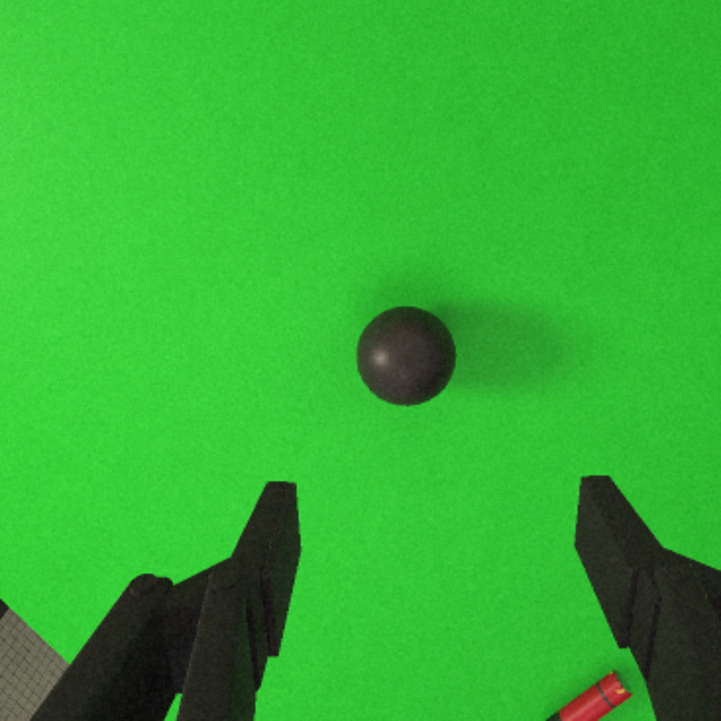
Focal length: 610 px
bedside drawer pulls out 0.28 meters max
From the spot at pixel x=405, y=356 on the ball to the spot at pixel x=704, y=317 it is 0.139 meters.
